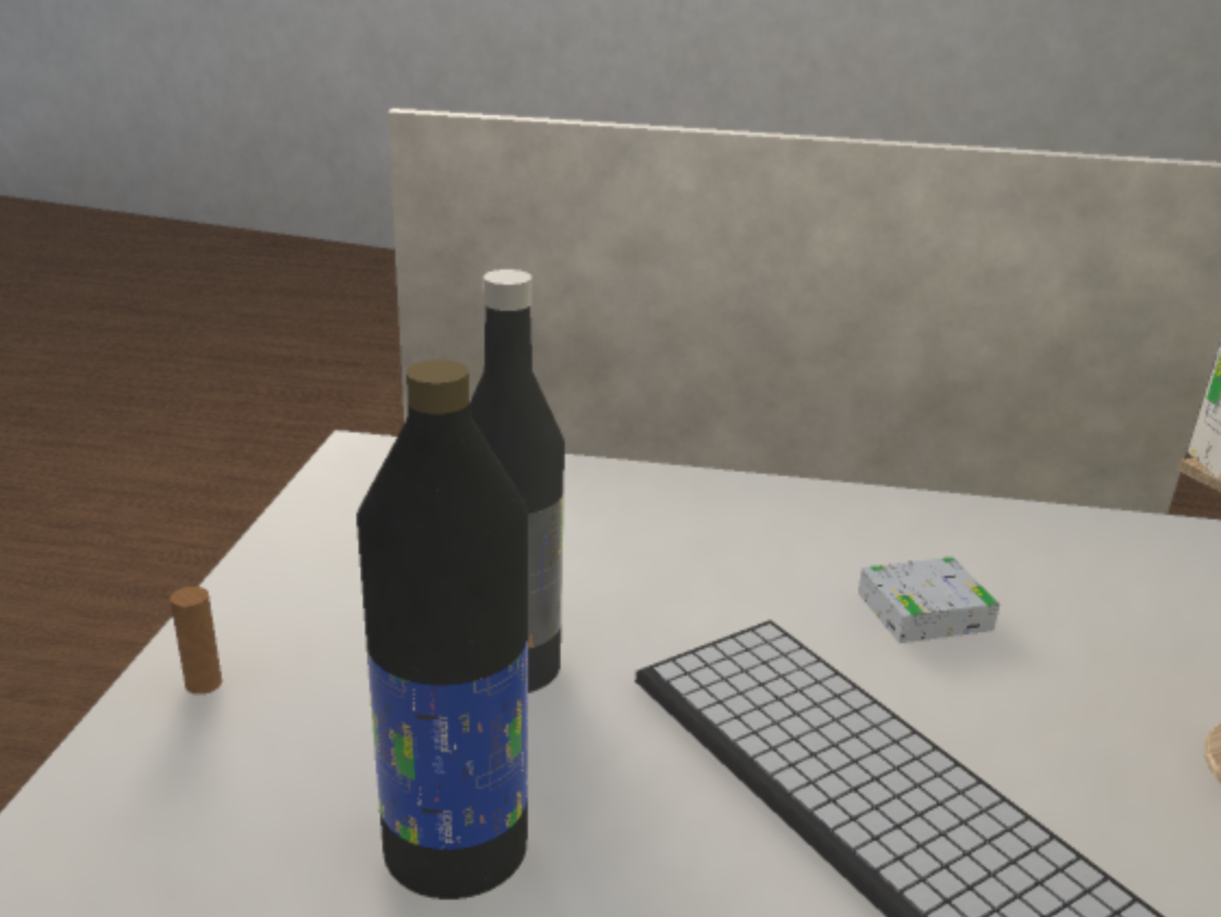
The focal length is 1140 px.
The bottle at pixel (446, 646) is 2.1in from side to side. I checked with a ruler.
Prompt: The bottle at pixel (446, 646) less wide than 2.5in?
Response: yep

